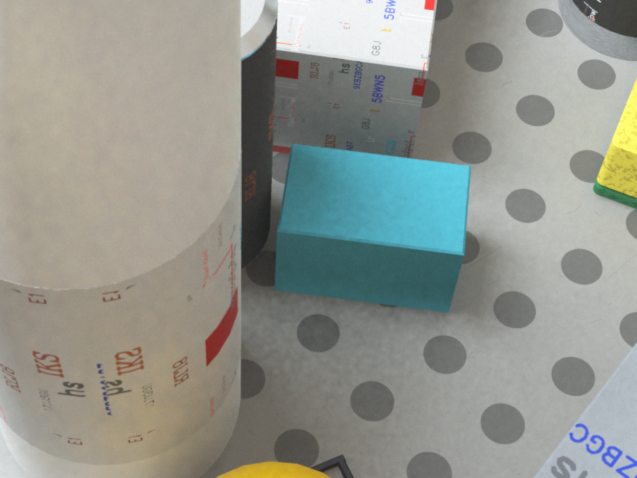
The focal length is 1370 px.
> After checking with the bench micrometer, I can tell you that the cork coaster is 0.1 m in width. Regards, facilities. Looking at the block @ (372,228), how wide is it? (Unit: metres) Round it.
0.07 m
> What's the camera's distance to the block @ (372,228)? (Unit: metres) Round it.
0.48 m
